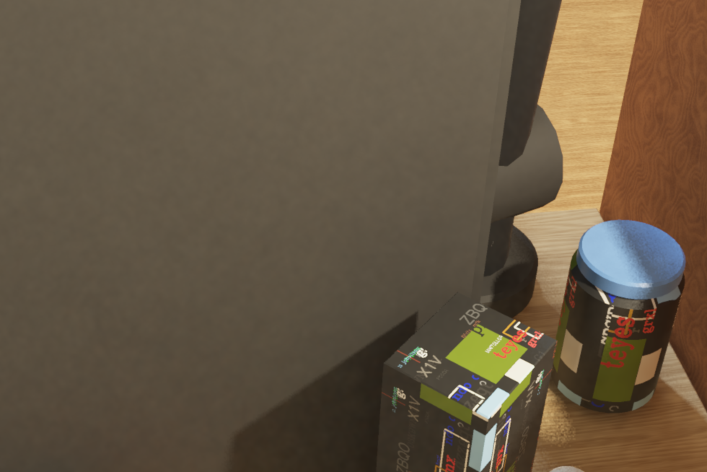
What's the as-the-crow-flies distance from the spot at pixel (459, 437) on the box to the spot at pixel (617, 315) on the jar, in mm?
Estimated: 235 millimeters.
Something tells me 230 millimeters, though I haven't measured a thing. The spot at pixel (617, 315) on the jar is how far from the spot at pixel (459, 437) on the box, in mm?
Close to 235 millimeters.
